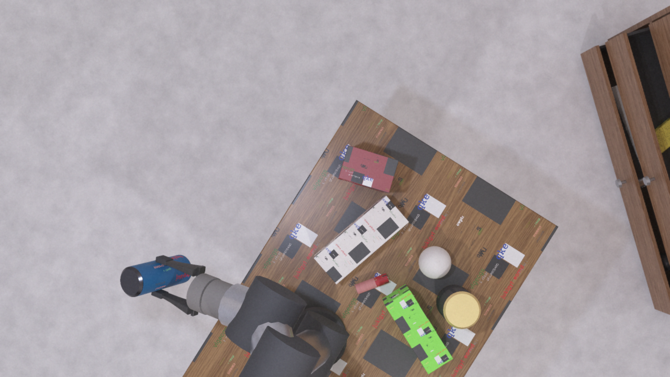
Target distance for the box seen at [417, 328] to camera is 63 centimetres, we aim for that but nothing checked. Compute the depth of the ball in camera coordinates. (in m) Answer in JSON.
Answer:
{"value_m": 1.49}
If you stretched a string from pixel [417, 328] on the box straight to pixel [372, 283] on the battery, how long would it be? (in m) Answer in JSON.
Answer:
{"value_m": 0.14}
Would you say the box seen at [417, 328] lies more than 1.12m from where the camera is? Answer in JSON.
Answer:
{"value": true}
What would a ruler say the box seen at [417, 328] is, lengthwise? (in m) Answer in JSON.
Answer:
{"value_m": 0.17}
